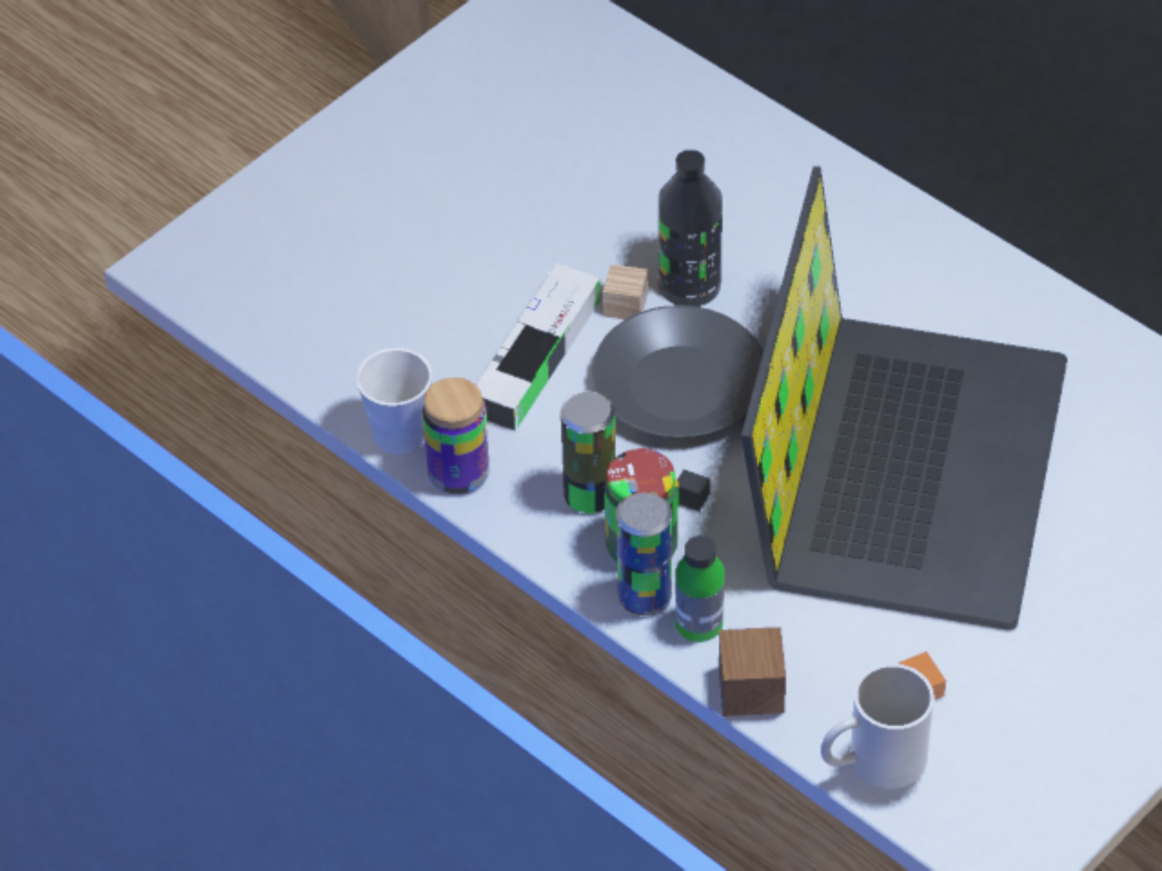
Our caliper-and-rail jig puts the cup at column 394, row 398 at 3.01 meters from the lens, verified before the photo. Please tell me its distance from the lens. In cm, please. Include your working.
Distance from the camera ≈ 301.0 cm, as given
There's nothing to calculate: the depth is 301.0 cm.
